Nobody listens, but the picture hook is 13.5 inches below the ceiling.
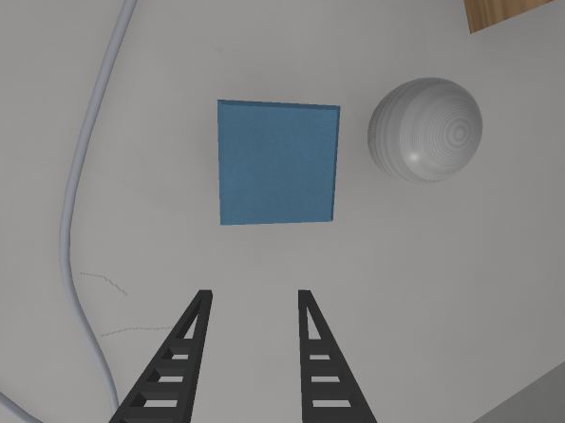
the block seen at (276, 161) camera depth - 3.6 inches.
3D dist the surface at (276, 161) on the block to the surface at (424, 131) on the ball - 2 inches.
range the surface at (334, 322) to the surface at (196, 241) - 3.2 inches.
